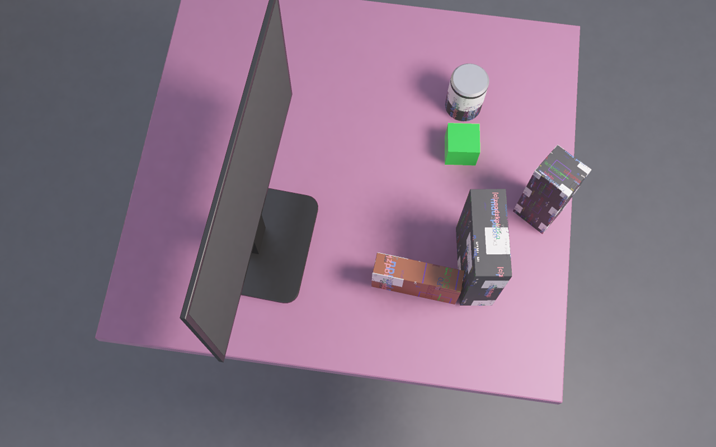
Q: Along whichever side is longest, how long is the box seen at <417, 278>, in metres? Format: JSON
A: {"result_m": 0.16}
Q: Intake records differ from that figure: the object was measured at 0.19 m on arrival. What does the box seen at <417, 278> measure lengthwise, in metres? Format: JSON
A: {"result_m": 0.19}
